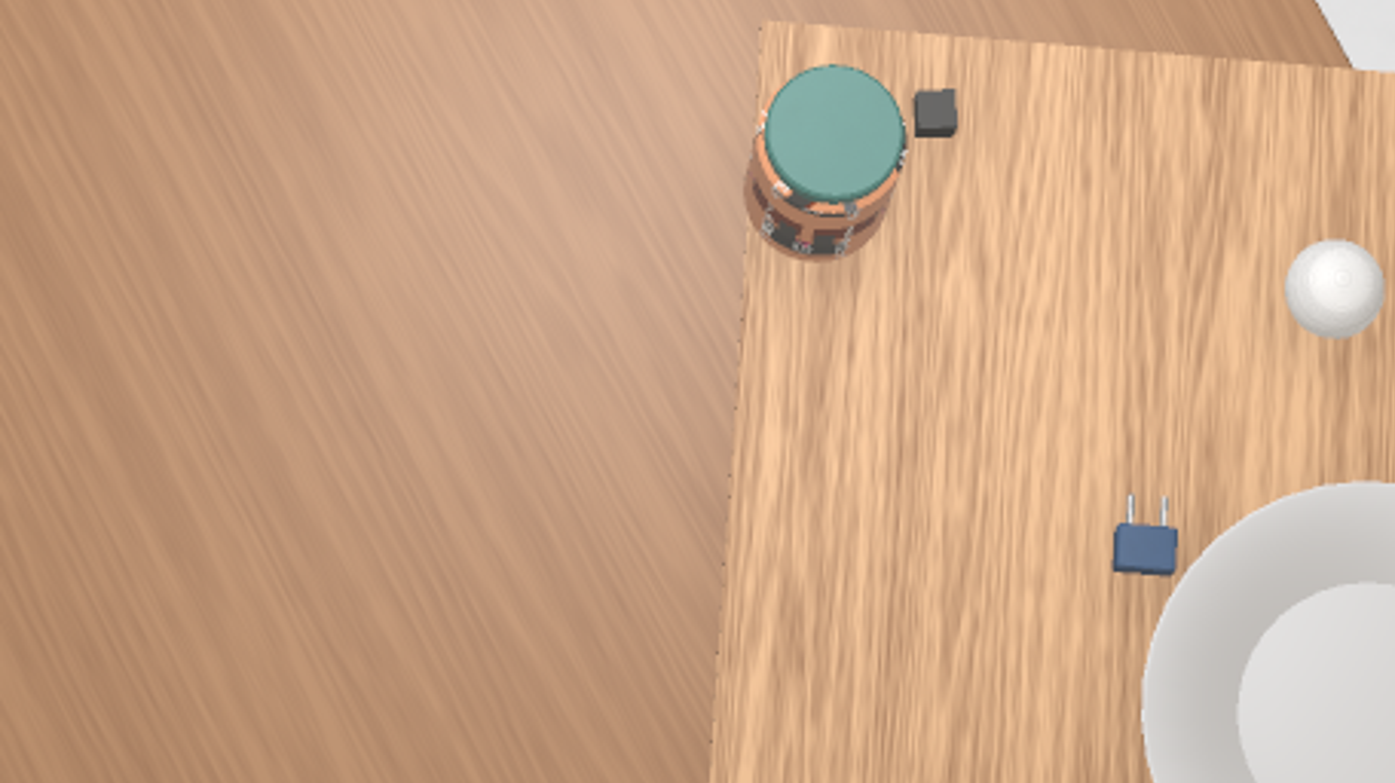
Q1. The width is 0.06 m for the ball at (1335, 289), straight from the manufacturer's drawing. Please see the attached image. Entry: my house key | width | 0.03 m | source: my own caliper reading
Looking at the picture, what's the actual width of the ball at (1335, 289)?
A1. 0.06 m.

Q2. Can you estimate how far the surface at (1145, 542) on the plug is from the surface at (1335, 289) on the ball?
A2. About 0.19 m.

